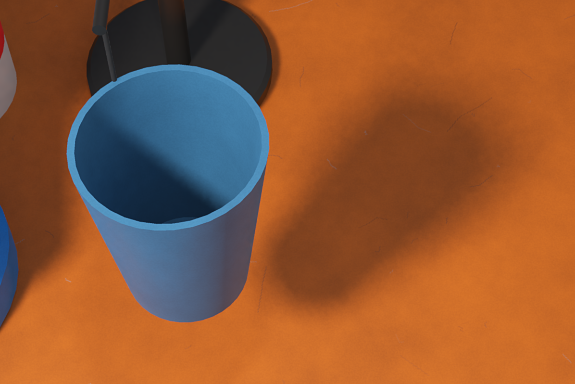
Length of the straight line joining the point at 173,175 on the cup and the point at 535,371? 244 millimetres.
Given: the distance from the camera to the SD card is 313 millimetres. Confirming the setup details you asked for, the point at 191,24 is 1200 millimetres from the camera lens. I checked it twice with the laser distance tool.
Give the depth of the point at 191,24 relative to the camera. 1200 millimetres.
